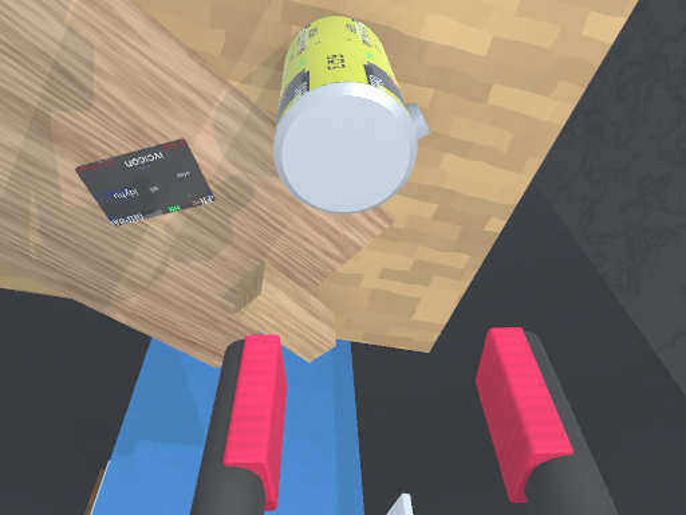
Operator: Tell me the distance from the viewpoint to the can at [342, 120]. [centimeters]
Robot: 20.6 centimeters
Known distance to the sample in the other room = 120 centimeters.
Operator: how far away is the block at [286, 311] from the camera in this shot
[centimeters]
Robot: 39.1 centimeters
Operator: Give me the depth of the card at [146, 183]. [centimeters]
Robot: 35.6 centimeters
